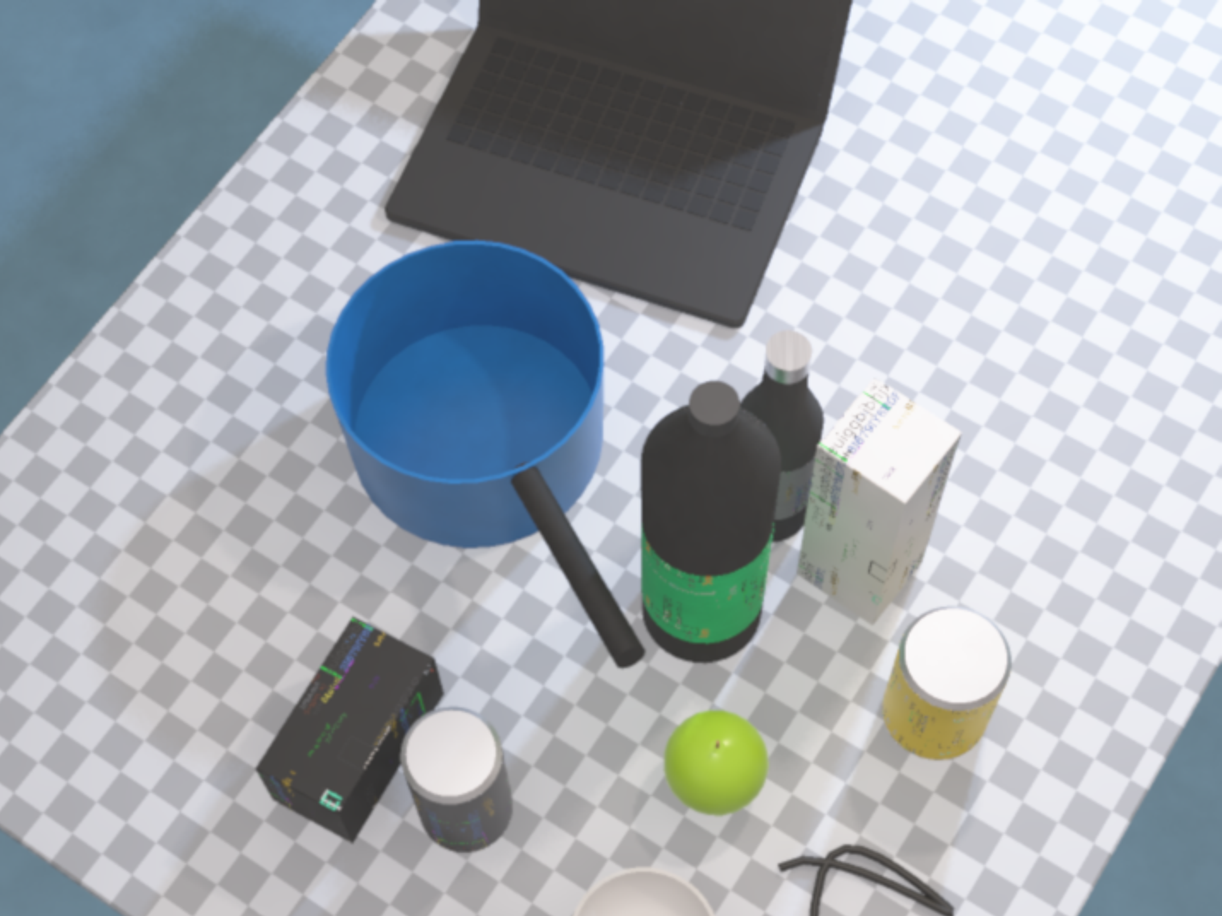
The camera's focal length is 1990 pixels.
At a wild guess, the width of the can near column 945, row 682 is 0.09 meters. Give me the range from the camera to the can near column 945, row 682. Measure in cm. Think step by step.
Actual size: about 7.1 cm
Edge pixels: (892, 665), (997, 700)
Apparent size = sqrt((997 - 892)^2 + (700 - 665)^2) = 111 px
Depth = focal length * actual size / apparent size = 1990 * 7.1 / 111 = 127.3 cm
